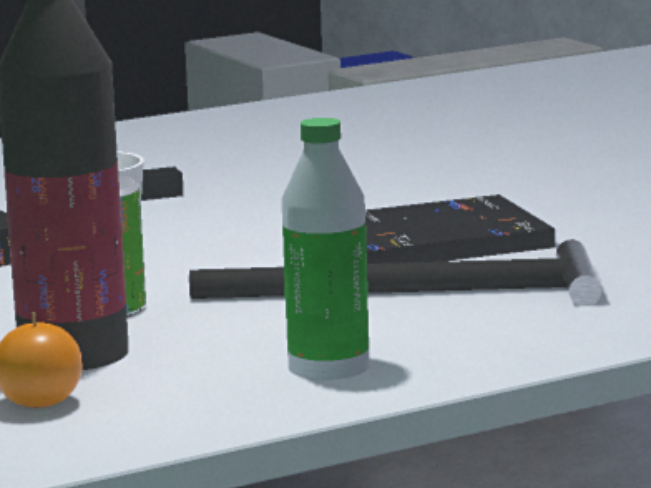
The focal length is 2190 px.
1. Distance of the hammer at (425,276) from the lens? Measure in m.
1.85 metres
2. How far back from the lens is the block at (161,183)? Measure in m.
2.19 metres
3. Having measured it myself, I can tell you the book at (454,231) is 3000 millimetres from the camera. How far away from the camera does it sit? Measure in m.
3 metres
